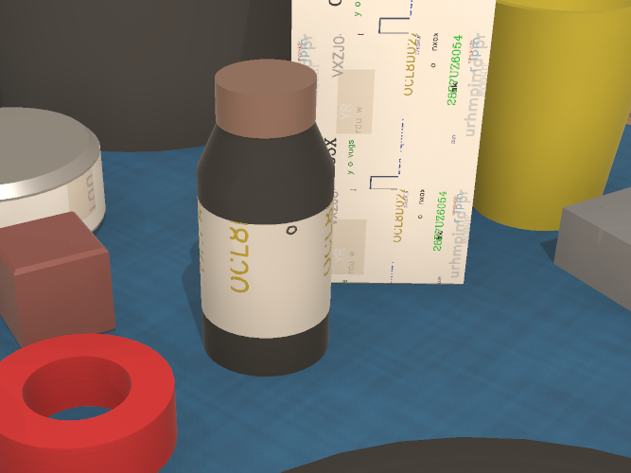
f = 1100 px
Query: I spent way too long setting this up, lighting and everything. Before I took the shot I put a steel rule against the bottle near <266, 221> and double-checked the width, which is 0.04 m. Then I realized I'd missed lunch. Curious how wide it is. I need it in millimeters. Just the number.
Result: 40
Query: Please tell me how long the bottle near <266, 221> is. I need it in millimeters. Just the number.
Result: 97
